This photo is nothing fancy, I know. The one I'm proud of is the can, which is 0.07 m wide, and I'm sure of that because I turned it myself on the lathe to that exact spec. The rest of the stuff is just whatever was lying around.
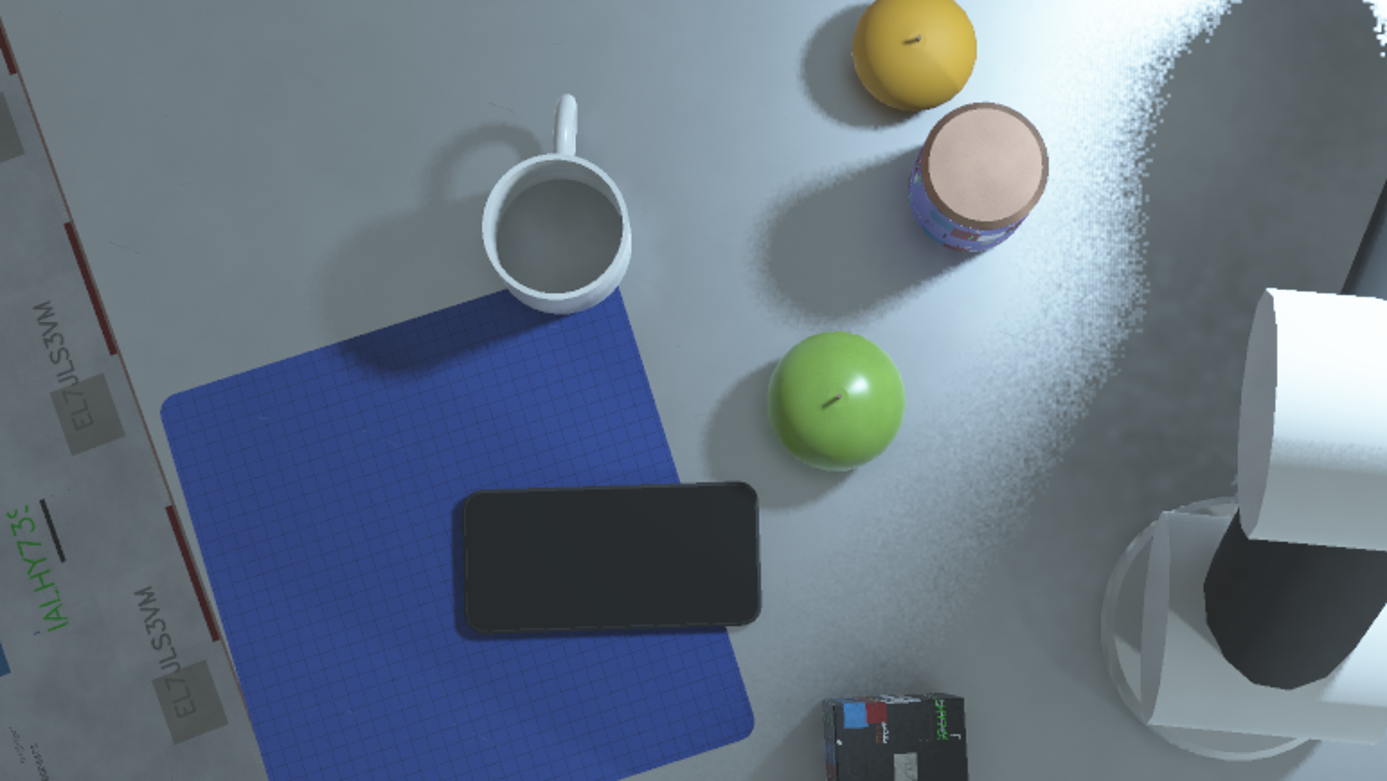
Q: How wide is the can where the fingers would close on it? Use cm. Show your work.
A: Actual span = 7.0 cm (as stated)
There's nothing to calculate: the width is 7.0 cm.
